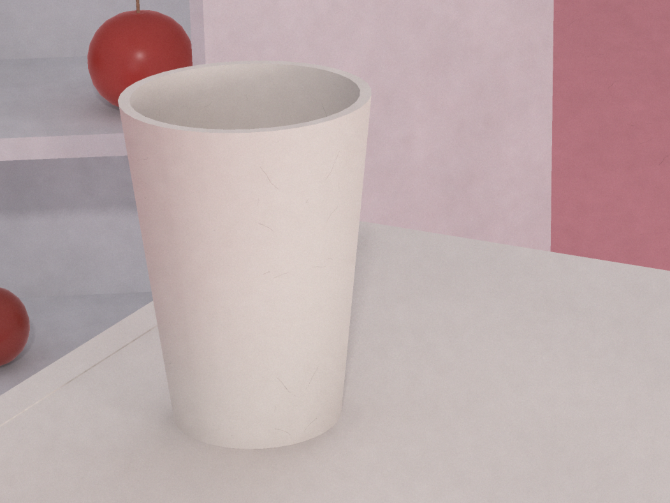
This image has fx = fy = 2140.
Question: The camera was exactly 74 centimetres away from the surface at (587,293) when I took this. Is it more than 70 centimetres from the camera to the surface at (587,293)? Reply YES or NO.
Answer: YES

